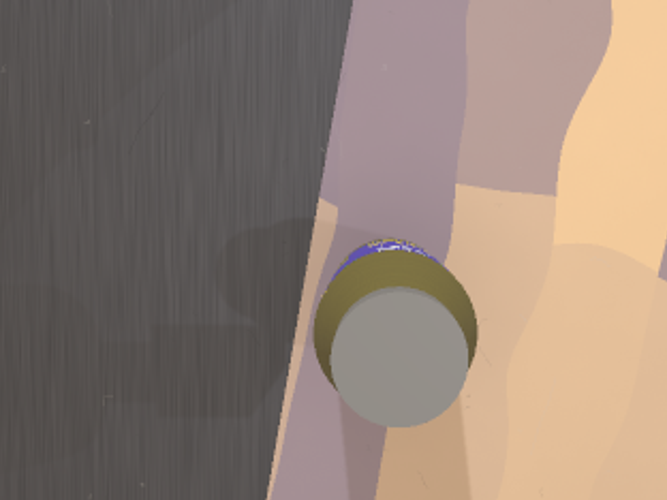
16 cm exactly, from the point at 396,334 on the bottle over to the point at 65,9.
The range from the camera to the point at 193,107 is 27 cm.
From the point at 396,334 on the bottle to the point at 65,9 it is 16 cm.
